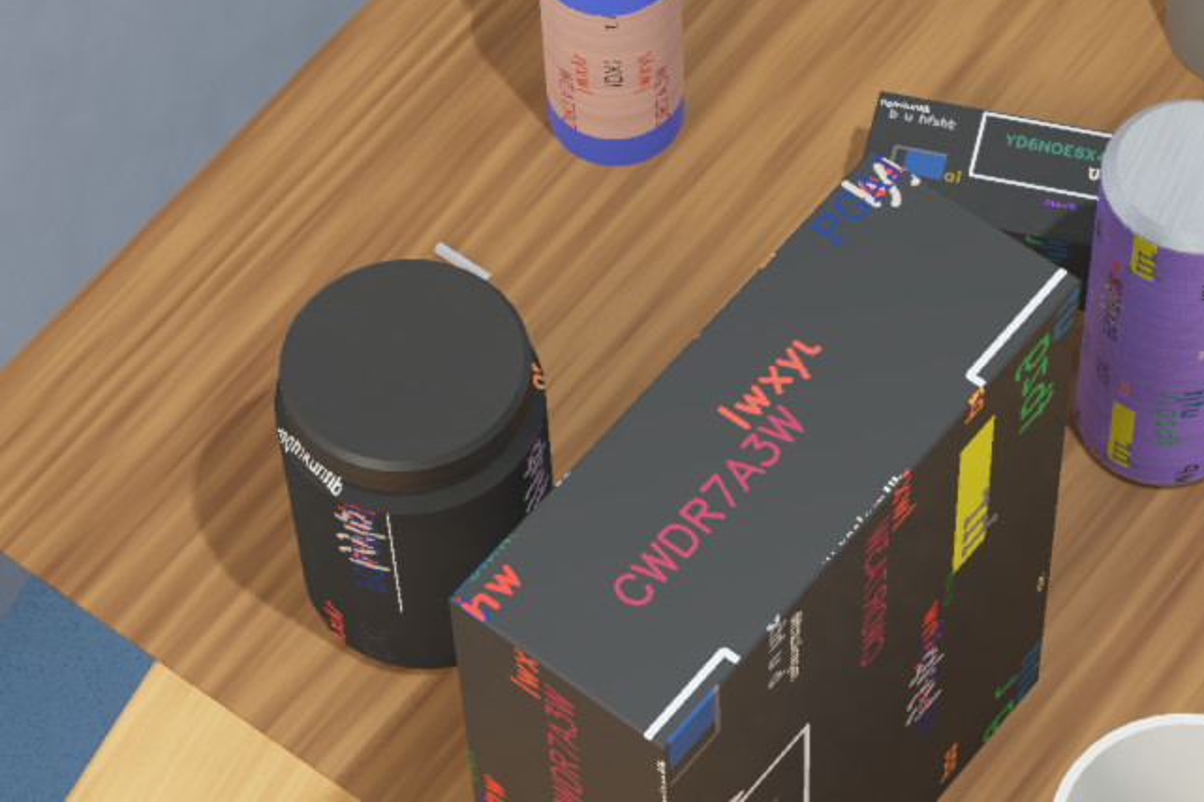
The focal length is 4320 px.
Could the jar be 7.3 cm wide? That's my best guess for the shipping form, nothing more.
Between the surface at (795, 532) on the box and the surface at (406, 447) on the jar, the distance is 16.8 cm.
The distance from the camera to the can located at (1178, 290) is 122 cm.
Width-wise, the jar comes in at 7.4 cm.
